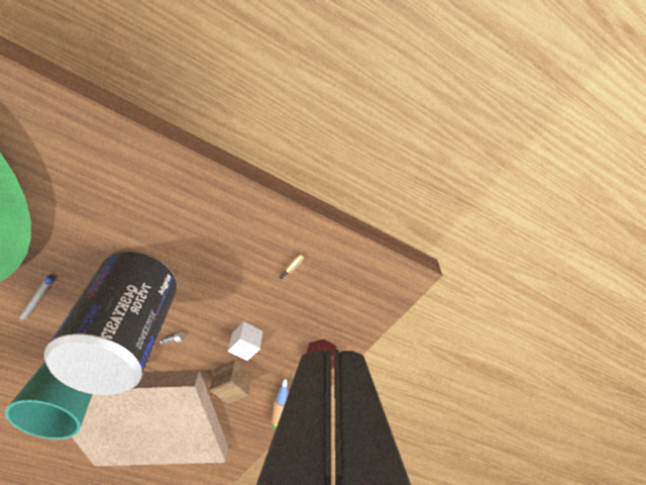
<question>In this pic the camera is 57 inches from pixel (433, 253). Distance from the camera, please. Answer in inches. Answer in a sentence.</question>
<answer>The scene depth at pixel (433, 253) is 57 inches.</answer>
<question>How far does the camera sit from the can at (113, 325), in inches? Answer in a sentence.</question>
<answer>The distance between the lens and the can at (113, 325) is 13 inches.</answer>
